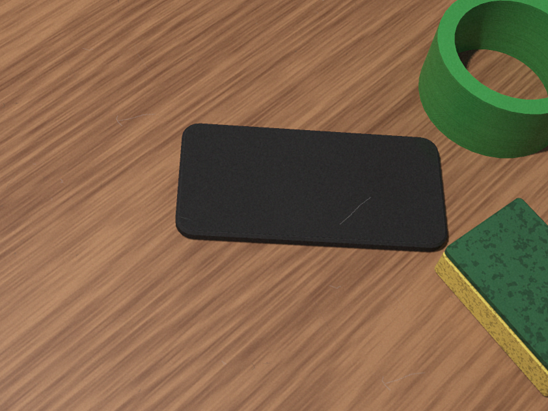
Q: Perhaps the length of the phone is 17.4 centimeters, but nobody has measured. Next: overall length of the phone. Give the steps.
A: Depth ≈ 49.9 cm
Opposite edges: (178, 180), (443, 194)
Apparent size = √((443 − 178)² + (194 − 180)²) = 265 px
Focal length ≈ 860 px
Actual size = depth × apparent size / focal length = 49.9 × 265 / 860 = 15.4 cm
